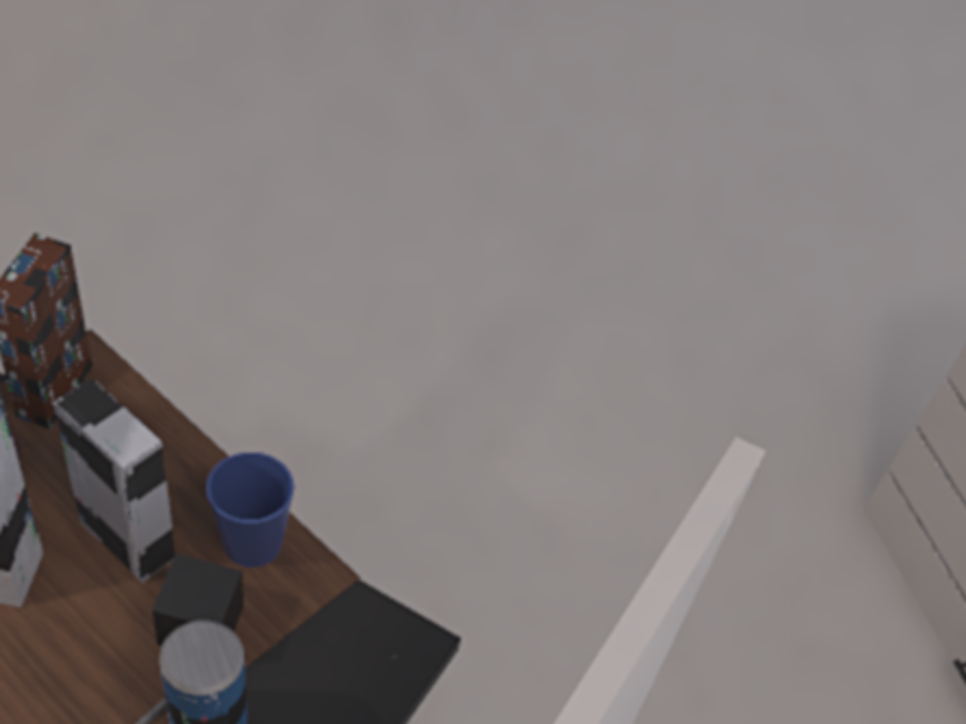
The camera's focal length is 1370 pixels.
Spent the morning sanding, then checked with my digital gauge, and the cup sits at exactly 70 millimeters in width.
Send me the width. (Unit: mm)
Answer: 70 millimeters
